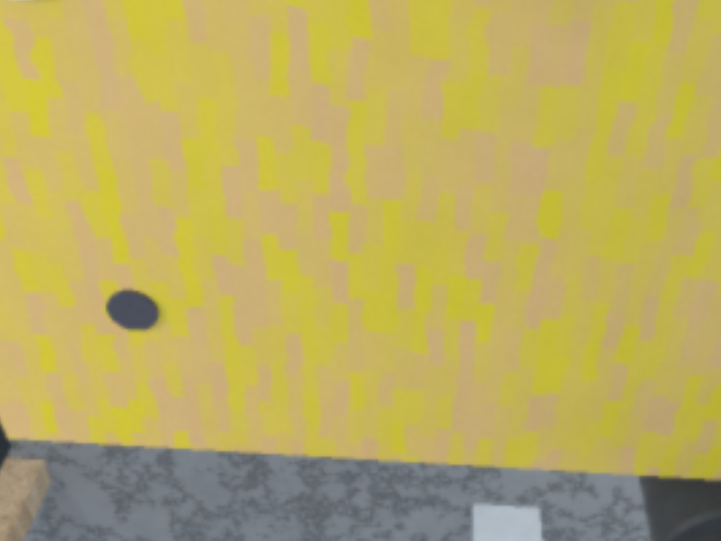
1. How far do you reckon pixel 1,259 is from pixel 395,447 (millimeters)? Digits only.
228
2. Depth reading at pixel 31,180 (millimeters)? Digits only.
432
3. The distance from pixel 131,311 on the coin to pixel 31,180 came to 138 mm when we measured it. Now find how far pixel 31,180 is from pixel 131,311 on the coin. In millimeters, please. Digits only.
138
